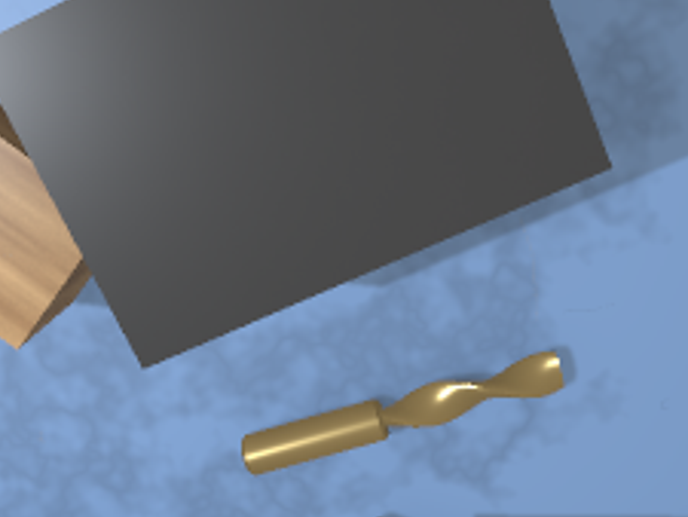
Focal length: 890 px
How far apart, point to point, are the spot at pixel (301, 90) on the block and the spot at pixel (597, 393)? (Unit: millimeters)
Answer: The Euclidean distance from the spot at pixel (301, 90) on the block to the spot at pixel (597, 393) measures 122 mm.
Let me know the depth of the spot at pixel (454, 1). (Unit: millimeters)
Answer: The spot at pixel (454, 1) sits 131 mm from the camera.
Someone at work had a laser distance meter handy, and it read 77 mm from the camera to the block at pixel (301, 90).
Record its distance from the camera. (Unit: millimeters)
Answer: The z-distance from the camera to the block at pixel (301, 90) is 77 mm.
